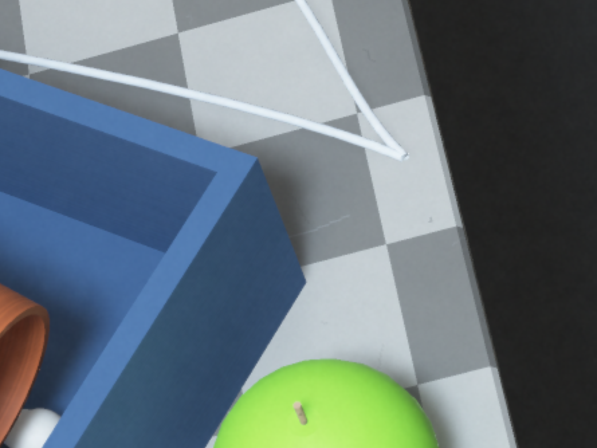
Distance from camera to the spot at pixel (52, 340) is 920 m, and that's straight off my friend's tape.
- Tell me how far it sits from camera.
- That 920 m doesn't fit this picture. I'd estimate 921 mm.
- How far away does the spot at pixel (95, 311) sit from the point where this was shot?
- Roughly 924 mm.
